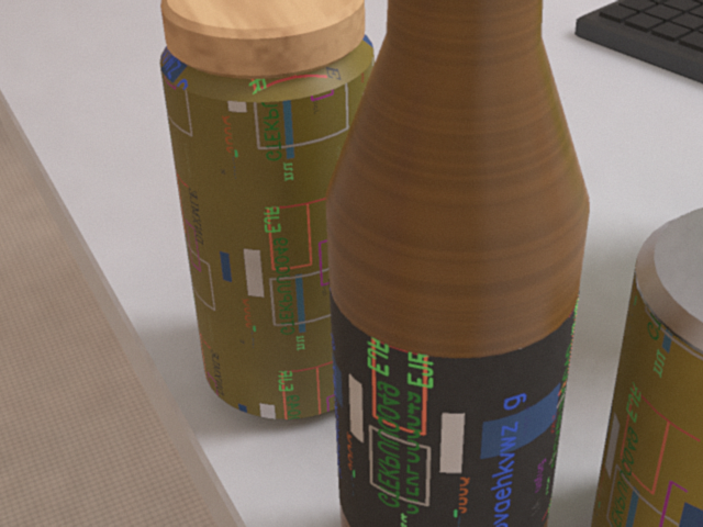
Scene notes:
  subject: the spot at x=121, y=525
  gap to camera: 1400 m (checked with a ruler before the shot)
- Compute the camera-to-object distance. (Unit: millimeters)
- I think there's been a mix-up: it looks like 1363 millimetres, not 1400 m.
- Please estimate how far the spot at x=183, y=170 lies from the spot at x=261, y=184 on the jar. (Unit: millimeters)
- 29 millimetres.
